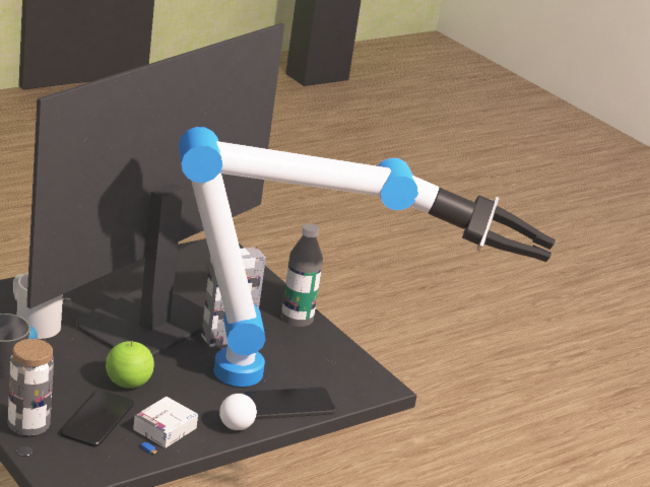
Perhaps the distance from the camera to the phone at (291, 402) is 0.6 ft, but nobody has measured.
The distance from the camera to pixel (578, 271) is 14.7 ft.
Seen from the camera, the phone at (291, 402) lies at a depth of 8.2 ft.
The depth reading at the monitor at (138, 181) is 8.1 ft.
